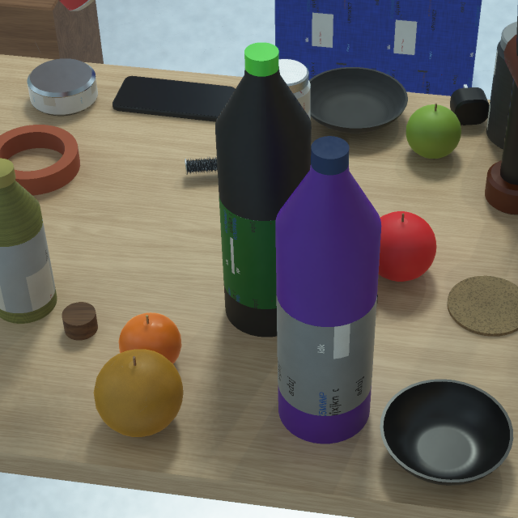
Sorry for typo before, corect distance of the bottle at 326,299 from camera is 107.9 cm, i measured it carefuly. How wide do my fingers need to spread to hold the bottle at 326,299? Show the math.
Depth ≈ 107.9 cm (your figure)
Endpoints: (277, 289), (376, 289)
Apparent size = 376 - 277 = 99 px
Focal length ≈ 1200 px
Actual size = depth · apparent size / focal length = 107.9 · 99 / 1200 = 8.9 cm
